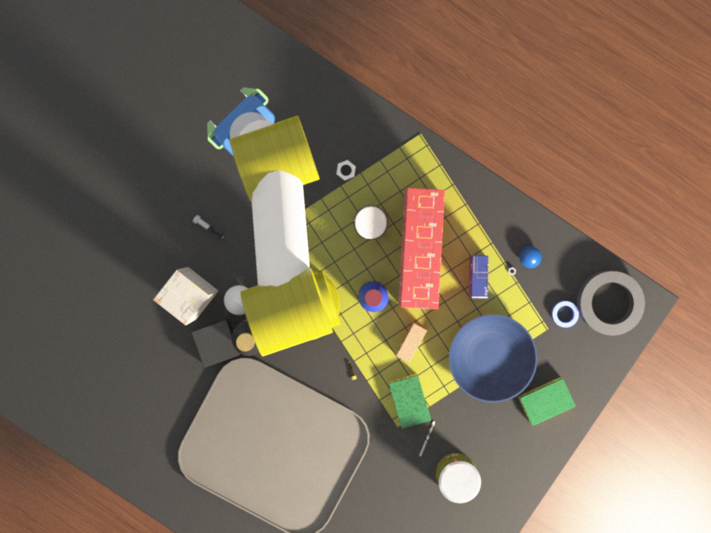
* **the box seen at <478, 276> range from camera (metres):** 2.84
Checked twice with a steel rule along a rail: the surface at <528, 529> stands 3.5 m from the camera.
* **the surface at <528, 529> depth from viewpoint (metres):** 3.5
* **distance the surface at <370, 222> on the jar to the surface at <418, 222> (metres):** 0.09
